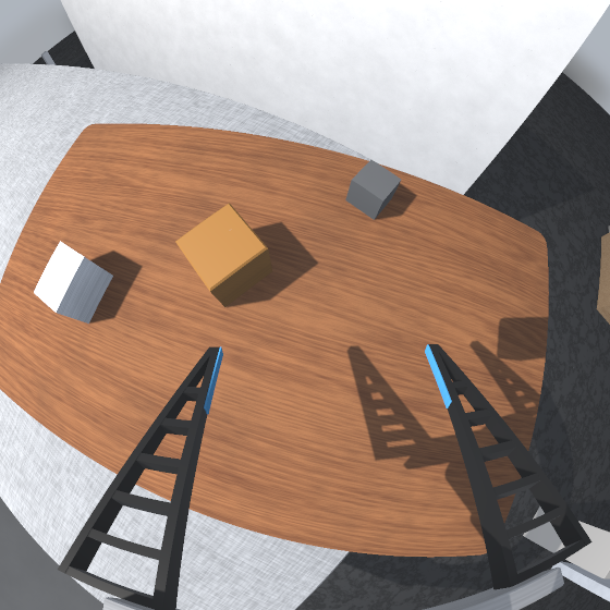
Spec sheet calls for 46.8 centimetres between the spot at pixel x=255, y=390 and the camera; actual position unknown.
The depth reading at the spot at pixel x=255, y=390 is 19.2 centimetres.
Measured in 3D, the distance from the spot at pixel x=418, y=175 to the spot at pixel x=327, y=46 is 37.4 centimetres.
